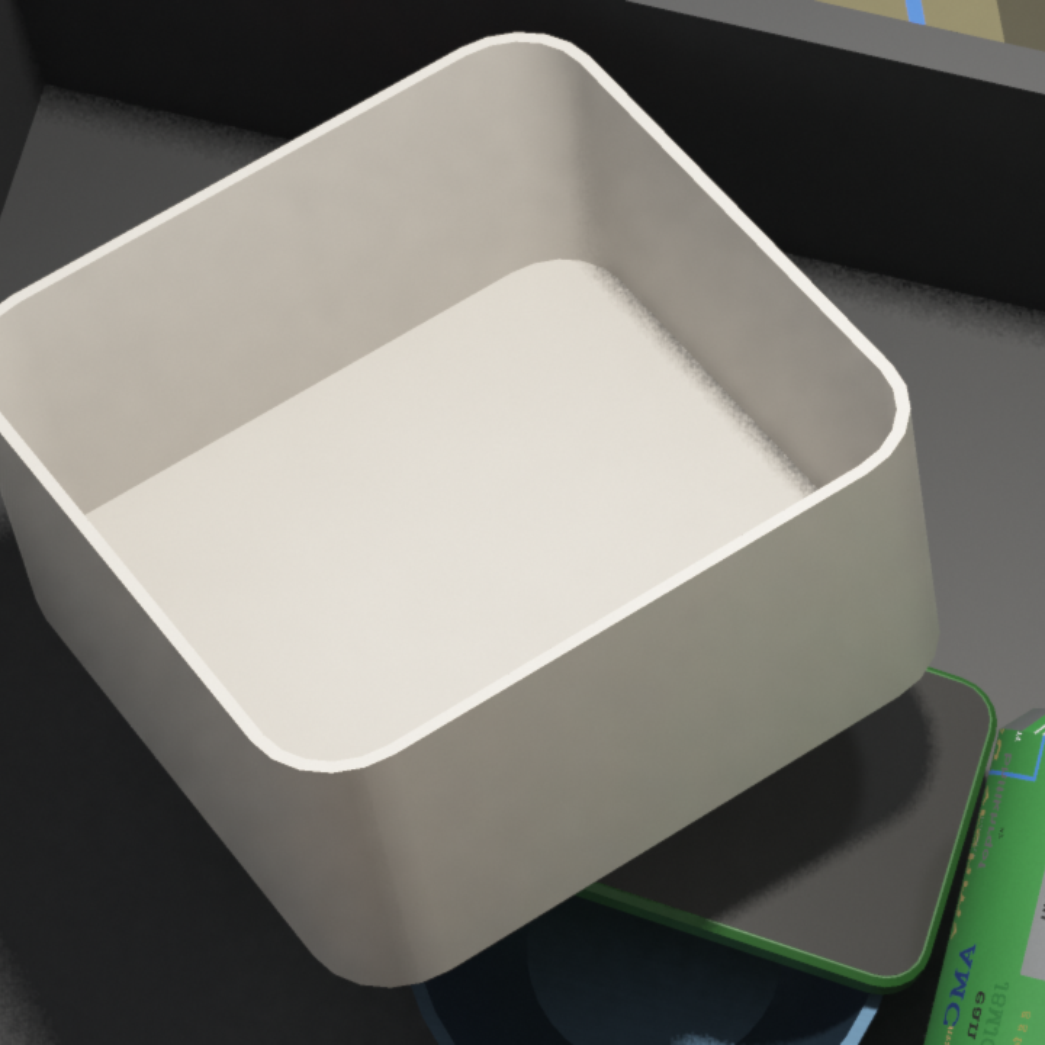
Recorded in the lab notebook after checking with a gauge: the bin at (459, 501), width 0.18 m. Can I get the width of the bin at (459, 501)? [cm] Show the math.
Actual size ≈ 18.0 cm, as given
Answer: 18.0 cm
